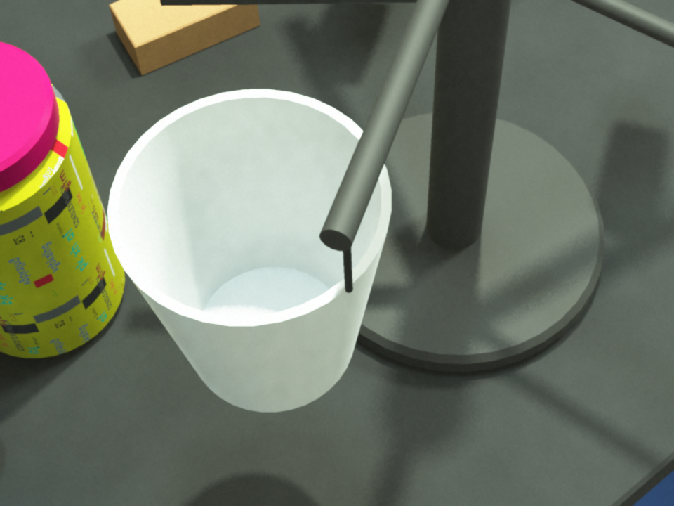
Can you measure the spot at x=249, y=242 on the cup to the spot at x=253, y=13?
about 25.1 cm
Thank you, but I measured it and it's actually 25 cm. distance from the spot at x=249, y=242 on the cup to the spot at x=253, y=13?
25 cm
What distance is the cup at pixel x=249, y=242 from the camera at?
about 43 cm
